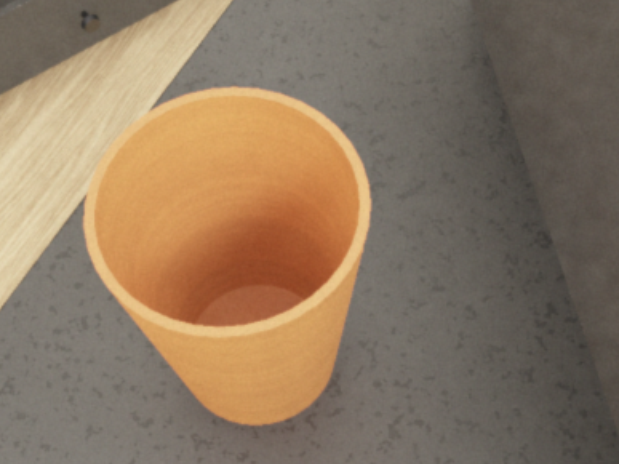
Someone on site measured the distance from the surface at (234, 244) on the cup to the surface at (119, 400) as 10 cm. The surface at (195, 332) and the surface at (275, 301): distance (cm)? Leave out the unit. 17
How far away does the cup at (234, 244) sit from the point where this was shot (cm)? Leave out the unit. 55
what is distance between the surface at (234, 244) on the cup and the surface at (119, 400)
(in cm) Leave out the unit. 10
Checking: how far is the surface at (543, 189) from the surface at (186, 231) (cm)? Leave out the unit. 20
